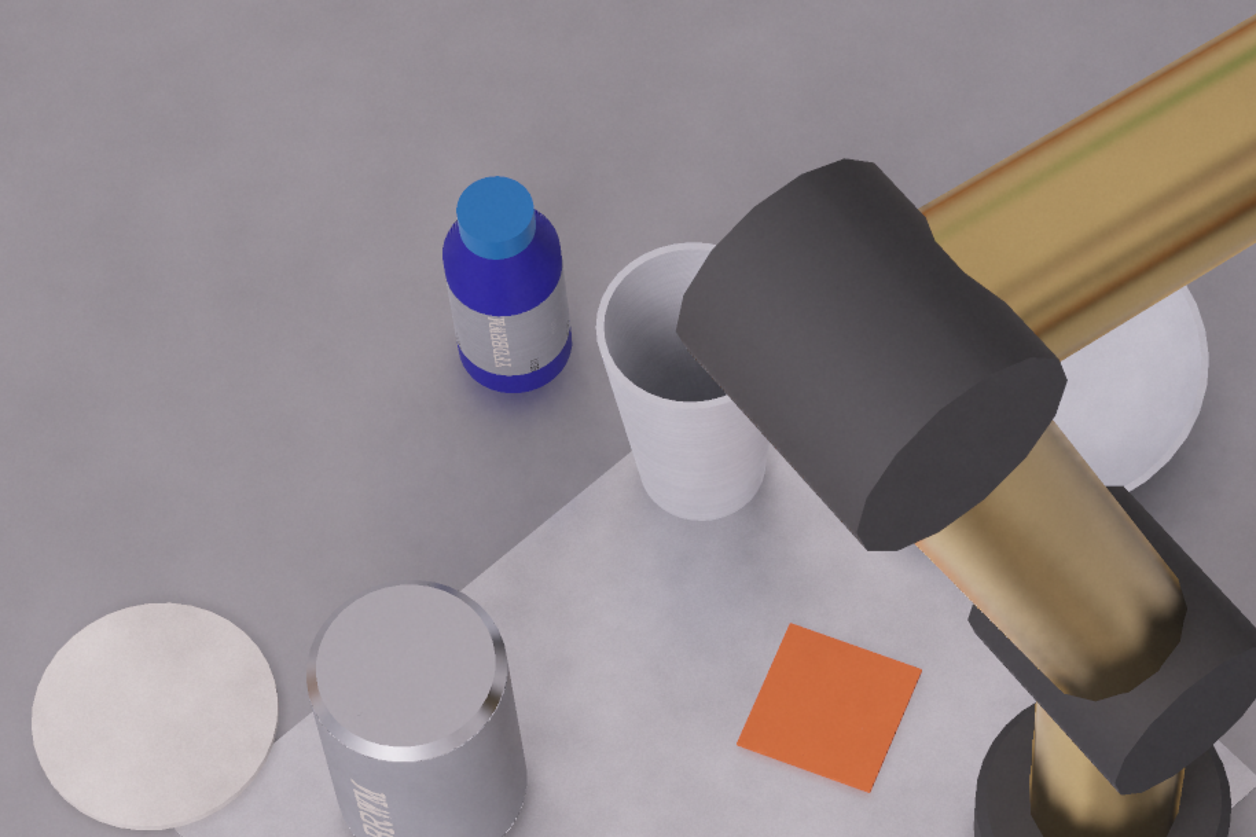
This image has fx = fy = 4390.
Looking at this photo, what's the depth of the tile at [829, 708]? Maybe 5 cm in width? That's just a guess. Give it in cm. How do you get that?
Real size ~ 5.6 cm
Edge pixels: (763, 683), (895, 731)
Size in the image = sqrt((895 - 763)**2 + (731 - 683)**2) = 140 px
Distance from the camera = focal length * real size / size in the image = 4390 * 5.6 / 140 = 175.6 cm
